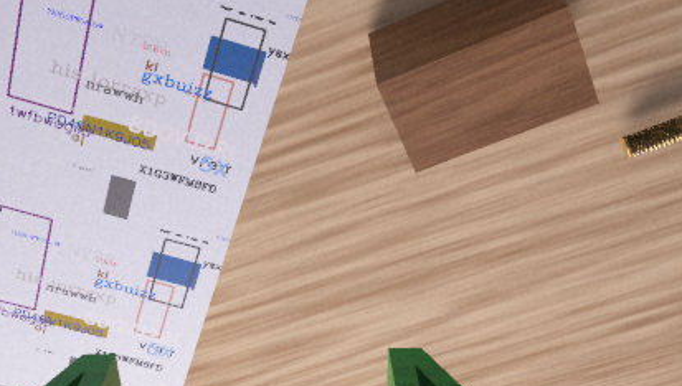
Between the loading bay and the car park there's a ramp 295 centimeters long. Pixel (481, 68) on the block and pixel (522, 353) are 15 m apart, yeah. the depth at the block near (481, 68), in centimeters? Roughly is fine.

20 centimeters

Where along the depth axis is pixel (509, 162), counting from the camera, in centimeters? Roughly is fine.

27 centimeters

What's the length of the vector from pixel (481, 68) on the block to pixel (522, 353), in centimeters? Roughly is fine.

That 15 m doesn't fit this picture. I'd estimate 15 centimeters.

